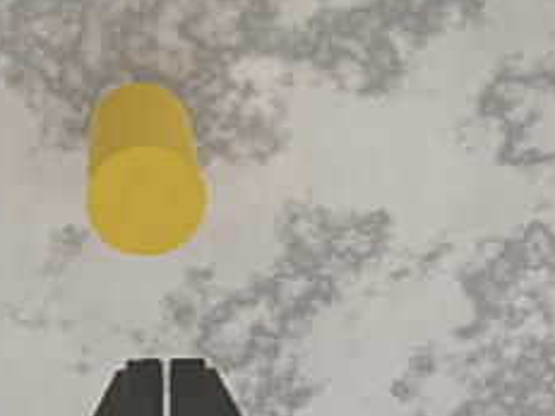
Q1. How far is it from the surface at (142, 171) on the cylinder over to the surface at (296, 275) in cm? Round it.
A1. 9

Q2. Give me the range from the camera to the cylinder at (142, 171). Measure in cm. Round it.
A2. 24

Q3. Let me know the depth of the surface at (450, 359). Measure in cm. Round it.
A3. 34

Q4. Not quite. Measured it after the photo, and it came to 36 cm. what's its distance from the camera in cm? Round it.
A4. 36

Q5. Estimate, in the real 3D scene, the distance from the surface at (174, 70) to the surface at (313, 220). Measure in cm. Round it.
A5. 7

